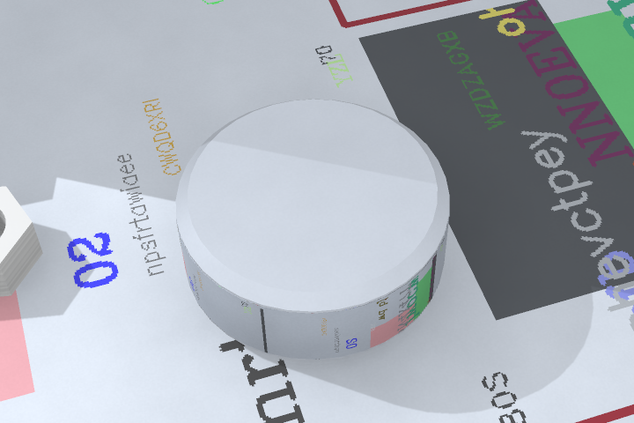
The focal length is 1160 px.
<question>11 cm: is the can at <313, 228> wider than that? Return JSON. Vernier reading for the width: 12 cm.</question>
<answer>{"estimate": true}</answer>
